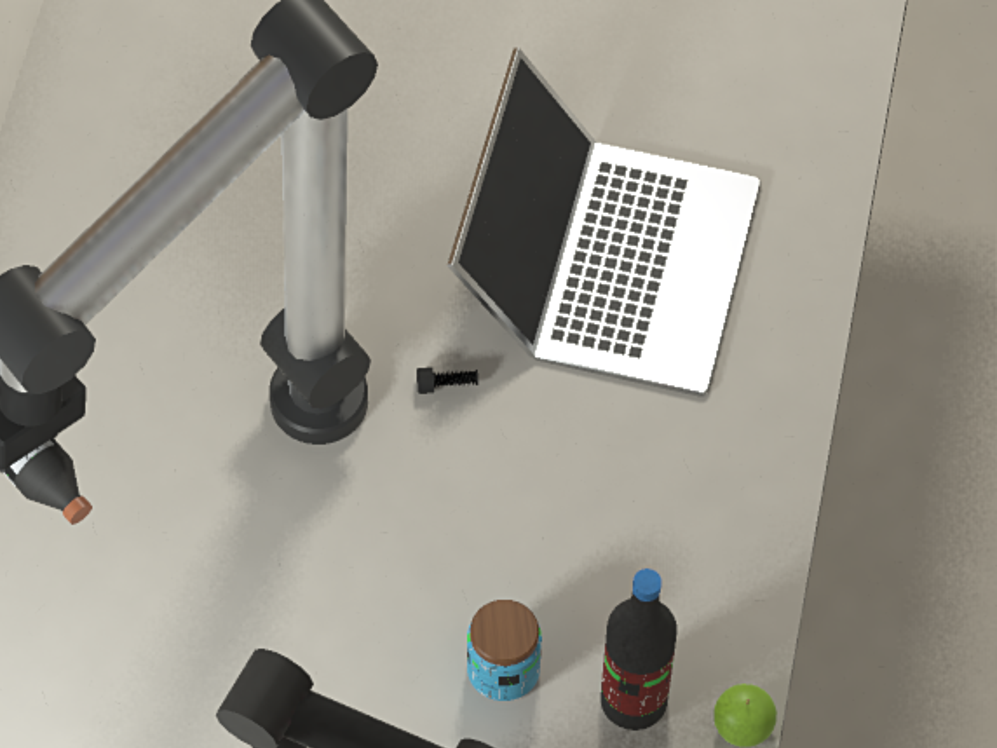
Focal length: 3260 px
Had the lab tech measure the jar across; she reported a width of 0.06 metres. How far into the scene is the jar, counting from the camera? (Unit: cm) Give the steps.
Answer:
True size ≈ 6.0 cm (your figure)
Endpoints: (467, 650), (541, 650)
Size in the image = 541 − 467 = 74 px
Distance from the camera = focal length × true size ÷ size in the image = 3260 × 6.0 ÷ 74 = 264.3 cm
